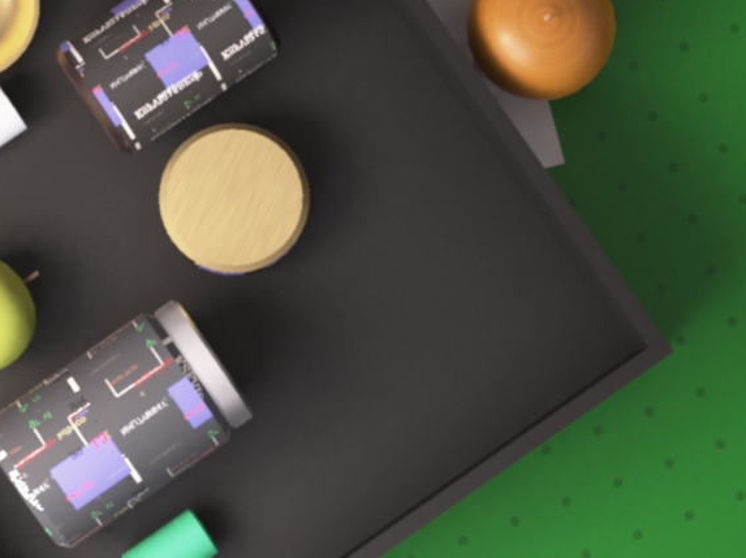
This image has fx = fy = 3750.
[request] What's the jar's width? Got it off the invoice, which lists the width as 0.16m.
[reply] 0.16m
